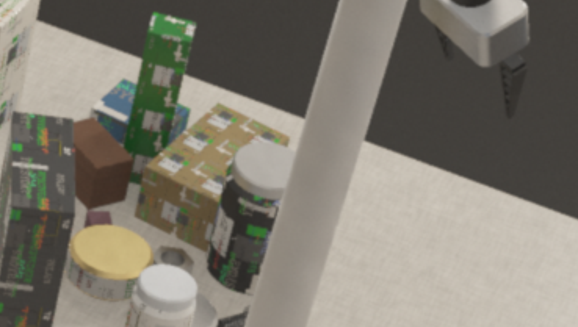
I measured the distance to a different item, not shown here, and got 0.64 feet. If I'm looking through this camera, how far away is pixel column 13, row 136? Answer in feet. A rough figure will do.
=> It's 9 feet away.
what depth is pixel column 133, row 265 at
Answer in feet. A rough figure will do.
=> Pixel column 133, row 265 sits about 9 feet away.
